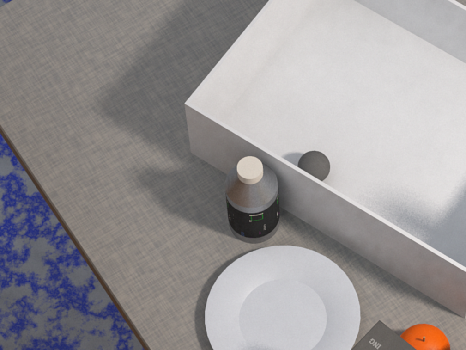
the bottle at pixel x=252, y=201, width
6 centimeters.

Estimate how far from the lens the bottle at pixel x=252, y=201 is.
246 centimeters.

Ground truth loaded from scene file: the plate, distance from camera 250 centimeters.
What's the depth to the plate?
250 centimeters.

